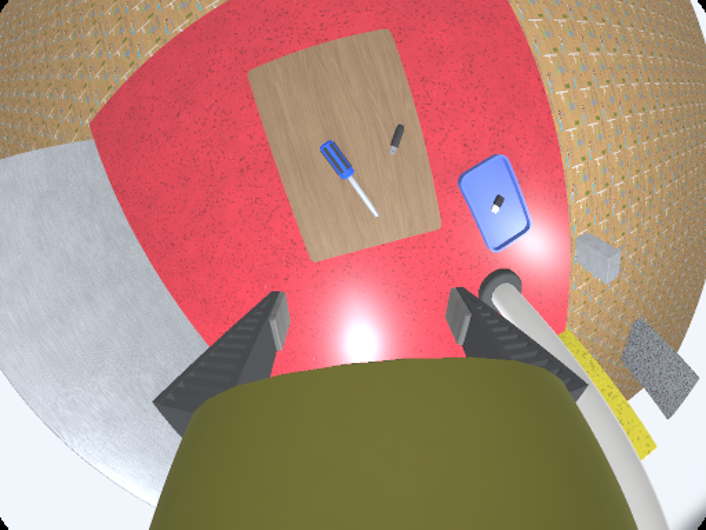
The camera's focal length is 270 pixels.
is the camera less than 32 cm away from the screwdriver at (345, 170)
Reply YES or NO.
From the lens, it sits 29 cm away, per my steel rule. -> YES
